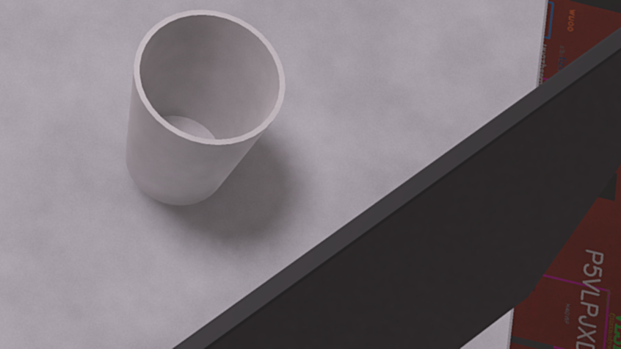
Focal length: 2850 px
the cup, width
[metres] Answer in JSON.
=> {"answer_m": 0.08}
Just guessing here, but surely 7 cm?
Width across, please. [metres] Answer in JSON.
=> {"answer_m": 0.08}
